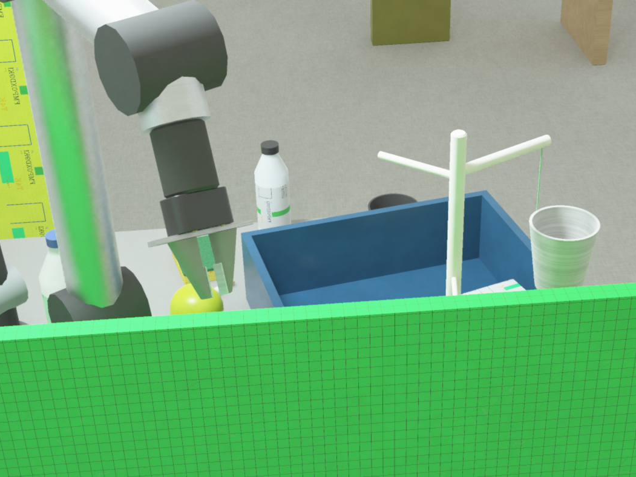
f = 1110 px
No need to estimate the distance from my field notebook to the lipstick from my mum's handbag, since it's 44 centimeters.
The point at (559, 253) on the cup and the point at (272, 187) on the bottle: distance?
66 centimeters.
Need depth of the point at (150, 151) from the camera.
409.7 centimeters.
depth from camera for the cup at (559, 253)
129.5 centimeters.
